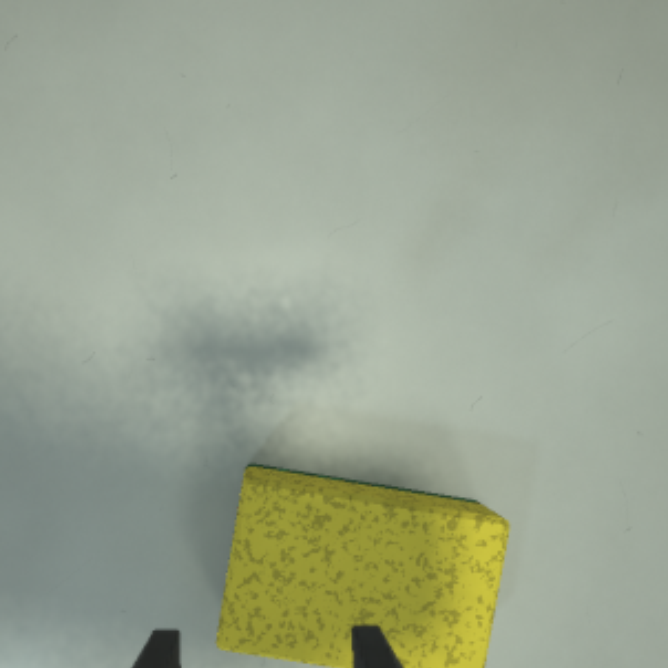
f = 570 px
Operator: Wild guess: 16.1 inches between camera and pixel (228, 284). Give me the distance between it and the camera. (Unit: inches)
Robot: 8.8 inches
